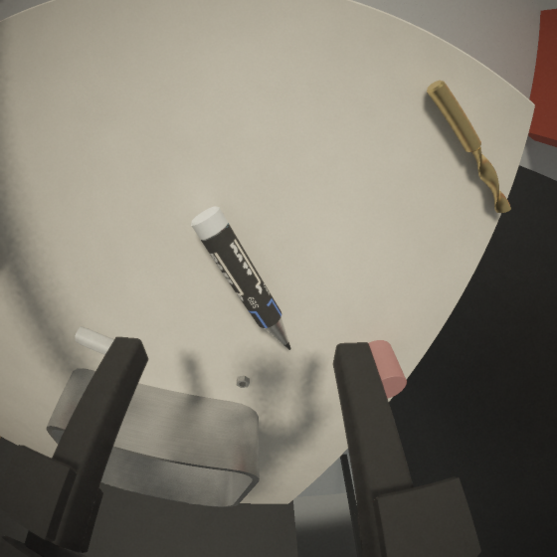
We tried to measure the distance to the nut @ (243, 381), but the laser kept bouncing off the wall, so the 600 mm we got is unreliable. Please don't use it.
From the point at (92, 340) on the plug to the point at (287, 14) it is 232 mm.
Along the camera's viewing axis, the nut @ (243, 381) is 206 mm out.
